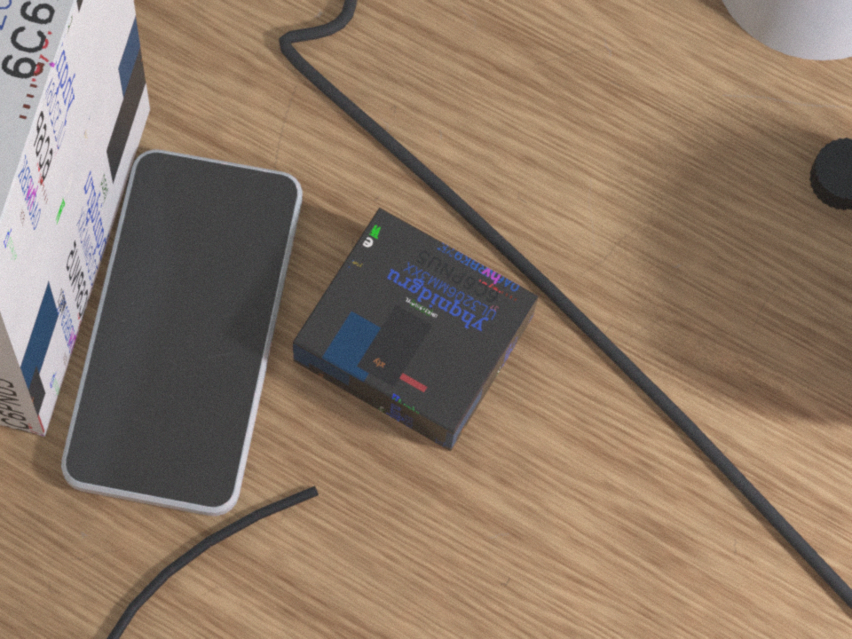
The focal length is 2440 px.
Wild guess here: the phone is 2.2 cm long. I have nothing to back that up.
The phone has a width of 7.5 cm.
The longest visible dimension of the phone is 15.4 cm.
